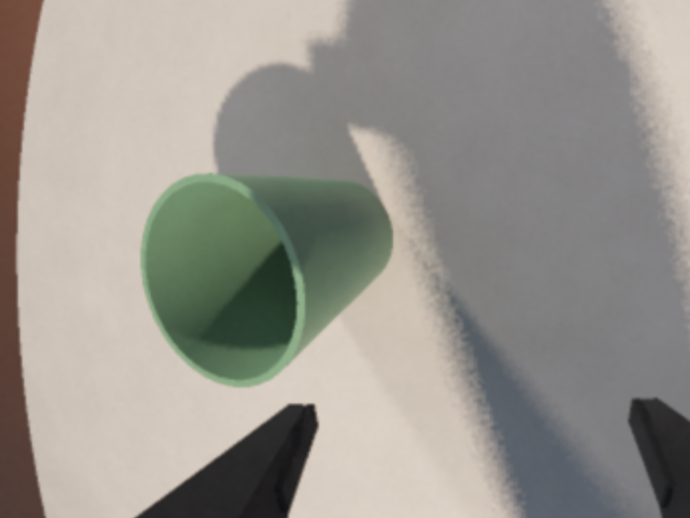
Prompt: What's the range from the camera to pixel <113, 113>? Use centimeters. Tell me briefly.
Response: 35.1 centimeters or so.

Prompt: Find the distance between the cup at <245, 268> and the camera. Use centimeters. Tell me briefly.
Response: Estimated at 26.1 centimeters.

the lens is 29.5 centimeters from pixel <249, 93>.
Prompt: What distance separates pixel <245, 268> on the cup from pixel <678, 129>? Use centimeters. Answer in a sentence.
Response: I get 20.2 centimeters.

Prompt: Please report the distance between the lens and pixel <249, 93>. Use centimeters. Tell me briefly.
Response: According to the information above, 29.5 centimeters.

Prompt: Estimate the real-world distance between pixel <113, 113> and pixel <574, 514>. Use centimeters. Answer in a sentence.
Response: It comes to 37.1 centimeters.

